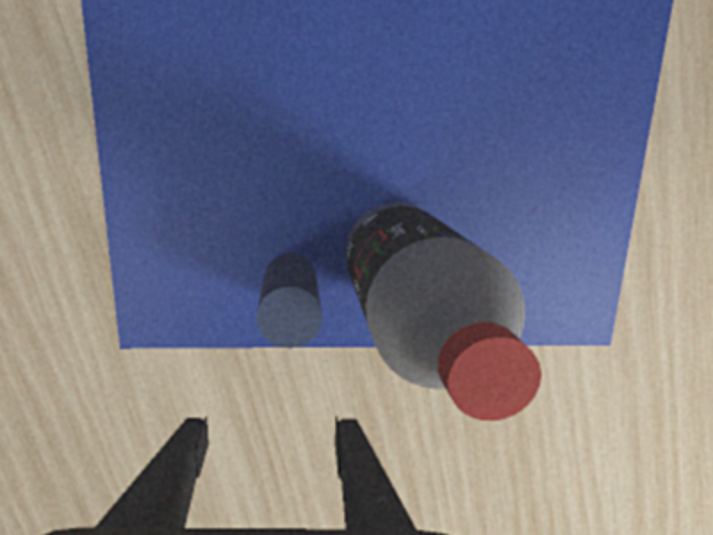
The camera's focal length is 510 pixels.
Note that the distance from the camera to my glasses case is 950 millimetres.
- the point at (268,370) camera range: 344 millimetres
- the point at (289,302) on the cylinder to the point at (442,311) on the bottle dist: 95 millimetres
